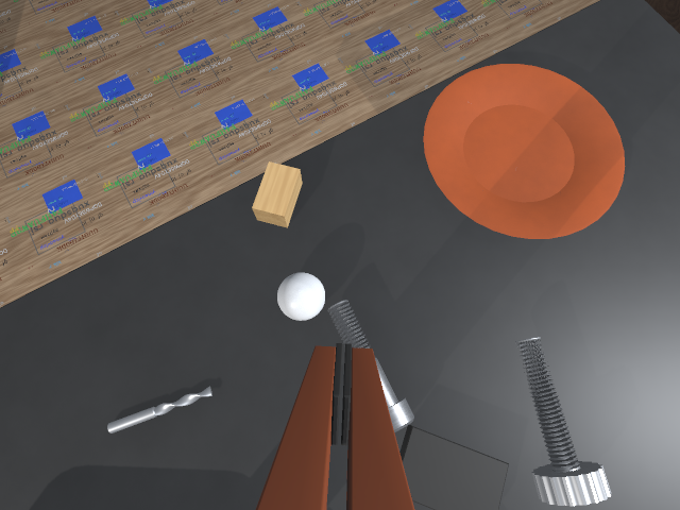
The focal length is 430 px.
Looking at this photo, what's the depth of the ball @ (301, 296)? around 338 mm
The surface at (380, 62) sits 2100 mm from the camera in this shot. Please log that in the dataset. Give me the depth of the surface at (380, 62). 2100 mm
